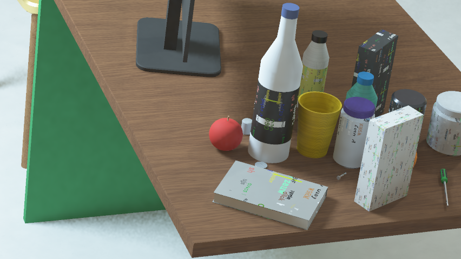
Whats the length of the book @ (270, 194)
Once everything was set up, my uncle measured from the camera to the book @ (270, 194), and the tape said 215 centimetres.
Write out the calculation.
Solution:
Depth ≈ 215.0 cm (from the question)
Opposite edges: (221, 180), (319, 209)
Apparent size = sqrt((319 - 221)^2 + (209 - 180)^2) = 102 px
Focal length ≈ 1580 px
Physical size = depth * apparent size / focal length = 215.0 * 102 / 1580 = 13.9 cm
